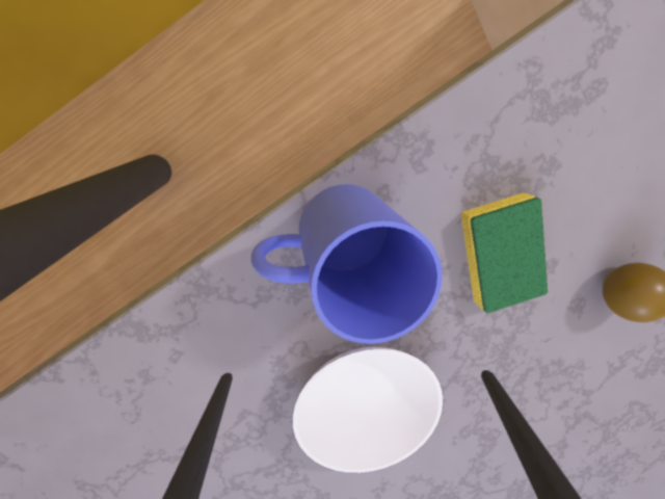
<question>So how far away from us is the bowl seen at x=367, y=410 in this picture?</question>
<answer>~15.7 inches</answer>
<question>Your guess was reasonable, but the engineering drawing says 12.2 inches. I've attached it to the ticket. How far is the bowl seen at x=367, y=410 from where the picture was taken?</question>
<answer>12.2 inches</answer>
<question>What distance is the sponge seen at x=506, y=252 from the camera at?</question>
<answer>~10.3 inches</answer>
